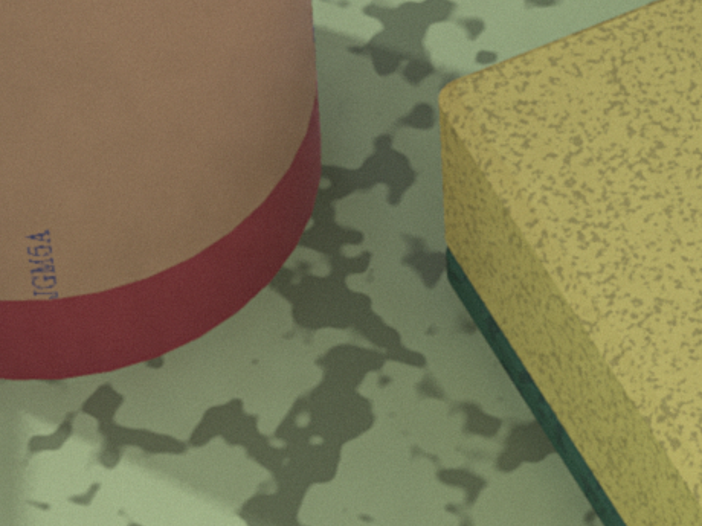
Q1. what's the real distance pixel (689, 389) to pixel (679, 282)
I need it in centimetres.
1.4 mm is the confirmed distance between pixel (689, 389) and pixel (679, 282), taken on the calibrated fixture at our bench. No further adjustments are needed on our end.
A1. 1.4 mm can't be right. It looks like about 1.4 cm.

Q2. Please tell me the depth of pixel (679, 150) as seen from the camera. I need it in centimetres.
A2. 58.3 cm

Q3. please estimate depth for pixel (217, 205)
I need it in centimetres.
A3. 59.8 cm

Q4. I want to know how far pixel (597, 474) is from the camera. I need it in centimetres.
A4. 58.8 cm

